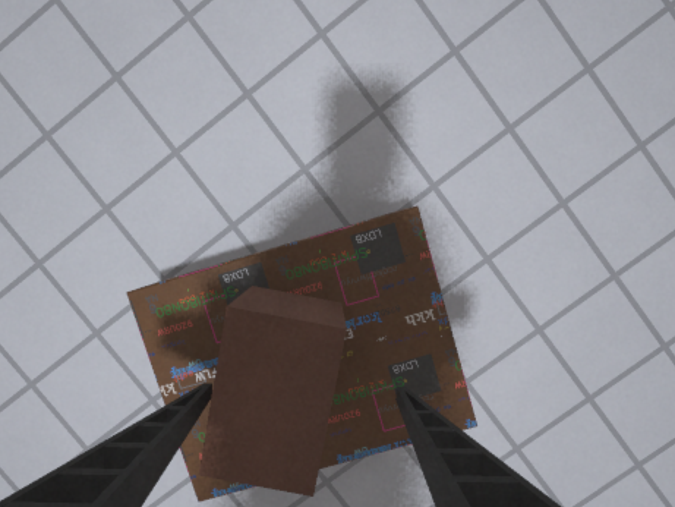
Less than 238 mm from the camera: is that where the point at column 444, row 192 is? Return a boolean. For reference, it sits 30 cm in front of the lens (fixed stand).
false

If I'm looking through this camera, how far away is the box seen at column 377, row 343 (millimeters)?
251

